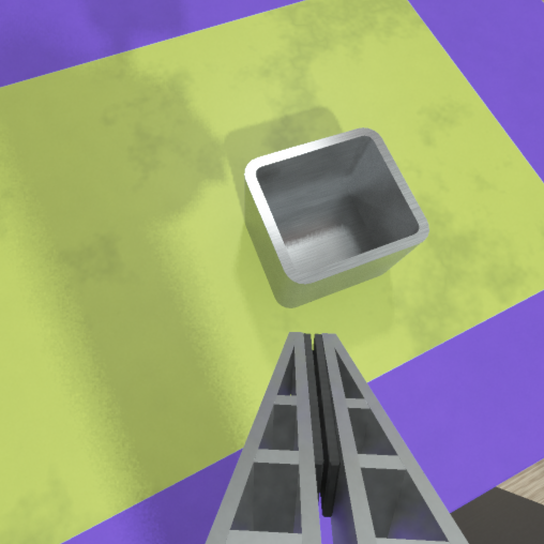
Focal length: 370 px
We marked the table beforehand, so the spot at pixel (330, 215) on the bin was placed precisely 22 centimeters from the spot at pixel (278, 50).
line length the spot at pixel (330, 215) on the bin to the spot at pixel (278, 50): 22 centimeters
